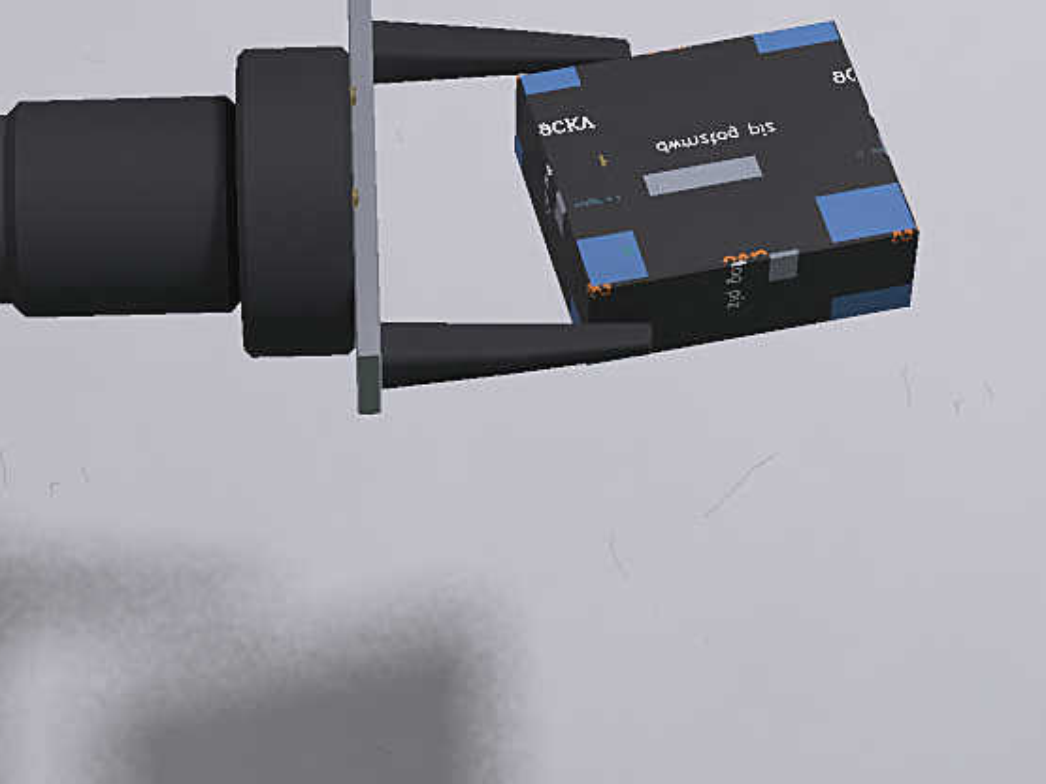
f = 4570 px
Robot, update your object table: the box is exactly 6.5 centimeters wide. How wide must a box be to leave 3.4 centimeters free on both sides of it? 13.3 centimeters
